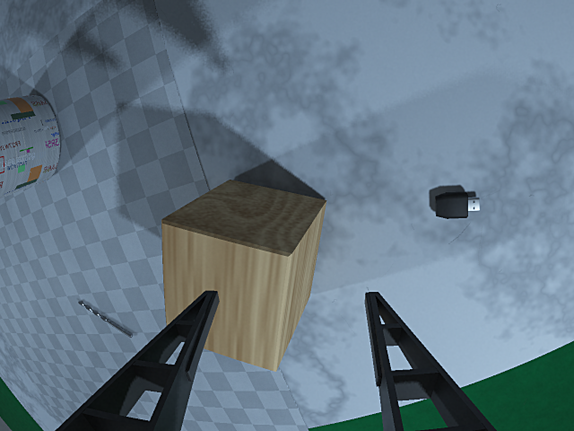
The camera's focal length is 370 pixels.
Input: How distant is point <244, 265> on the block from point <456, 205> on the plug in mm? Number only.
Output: 116
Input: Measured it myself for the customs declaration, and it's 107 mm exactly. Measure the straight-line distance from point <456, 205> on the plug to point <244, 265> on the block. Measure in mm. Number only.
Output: 107
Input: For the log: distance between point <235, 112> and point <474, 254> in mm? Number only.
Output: 151
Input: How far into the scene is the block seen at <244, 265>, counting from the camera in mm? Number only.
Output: 142
